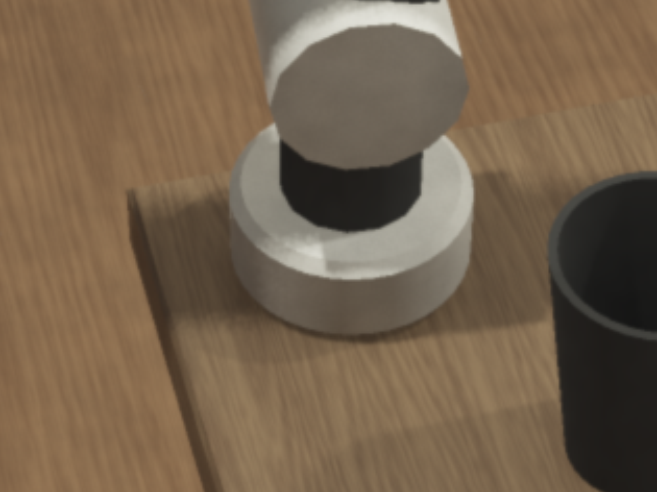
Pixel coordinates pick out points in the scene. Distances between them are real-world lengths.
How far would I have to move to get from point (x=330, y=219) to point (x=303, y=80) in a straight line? Estimated: 7.8 centimeters.
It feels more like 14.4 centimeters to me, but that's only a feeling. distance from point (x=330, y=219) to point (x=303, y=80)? Around 7.8 centimeters, point to point.
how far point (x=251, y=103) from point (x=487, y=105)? It comes to 17.7 centimeters.
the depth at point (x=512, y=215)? Maybe 101.8 centimeters.
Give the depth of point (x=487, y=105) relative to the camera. Roughly 222.7 centimeters.
